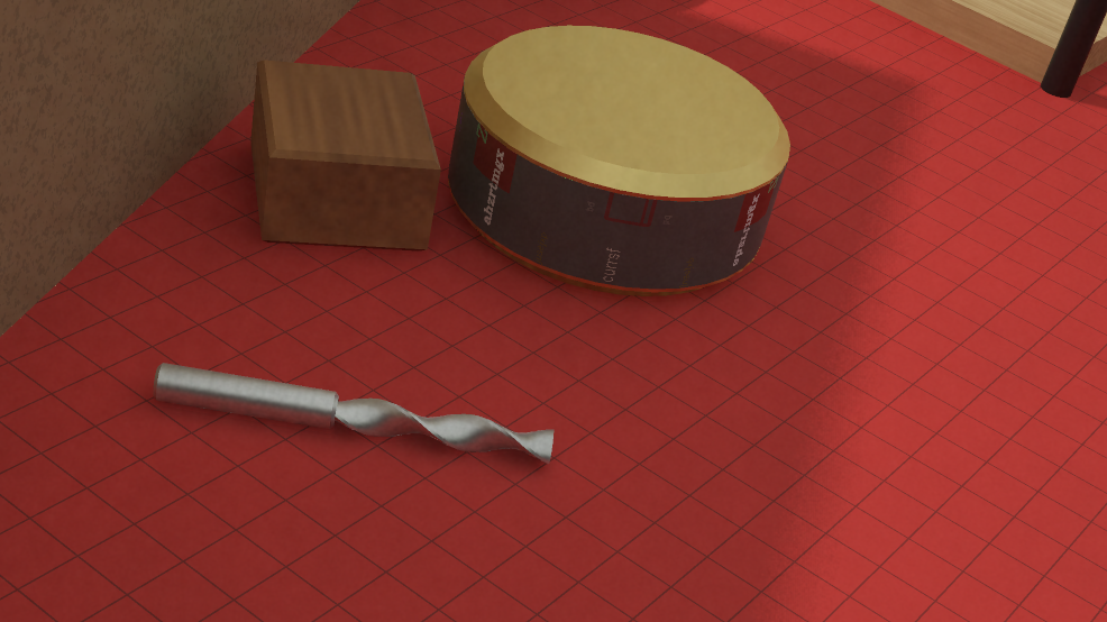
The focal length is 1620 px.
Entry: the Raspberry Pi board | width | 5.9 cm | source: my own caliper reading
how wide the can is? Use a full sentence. The span of the can from edge to edge is 8.1 cm.
